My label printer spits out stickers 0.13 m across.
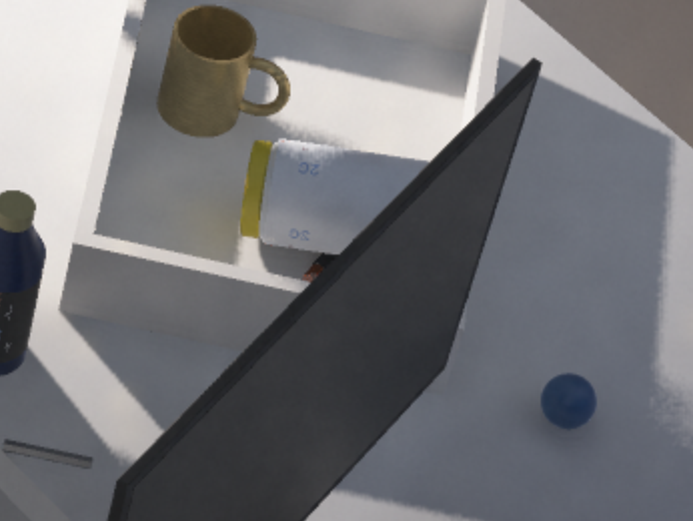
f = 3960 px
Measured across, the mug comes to 0.1 m.
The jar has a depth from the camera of 3.02 m.
